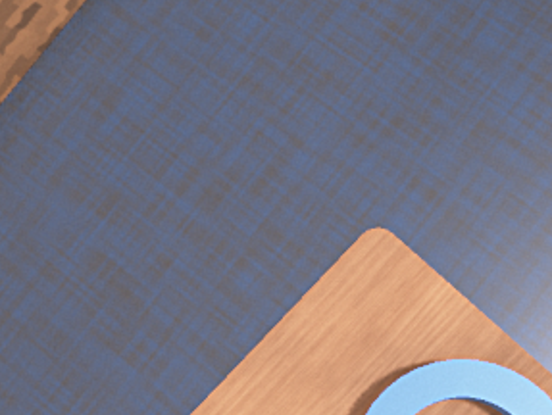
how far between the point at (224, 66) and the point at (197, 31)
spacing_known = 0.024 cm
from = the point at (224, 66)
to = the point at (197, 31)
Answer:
It looks closer to 2.9 cm, so I'd double-check that 0.024 cm.
